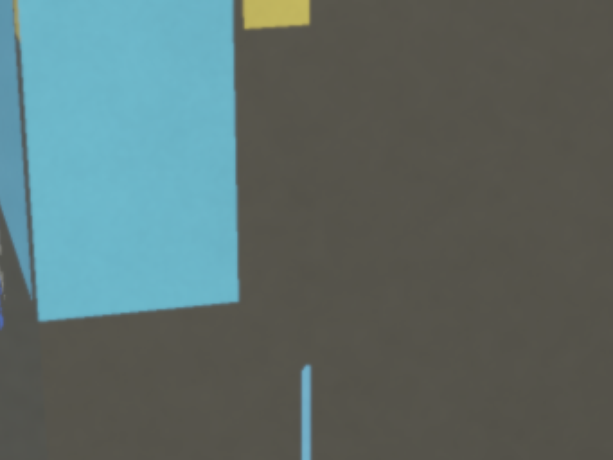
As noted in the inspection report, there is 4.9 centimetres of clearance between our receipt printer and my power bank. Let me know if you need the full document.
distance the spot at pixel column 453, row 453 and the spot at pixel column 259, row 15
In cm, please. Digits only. 4.8
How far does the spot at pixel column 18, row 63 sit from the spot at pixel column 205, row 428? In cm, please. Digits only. 3.8
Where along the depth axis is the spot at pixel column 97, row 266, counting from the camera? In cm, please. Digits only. 15.9
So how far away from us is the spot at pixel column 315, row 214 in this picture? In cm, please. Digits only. 16.2
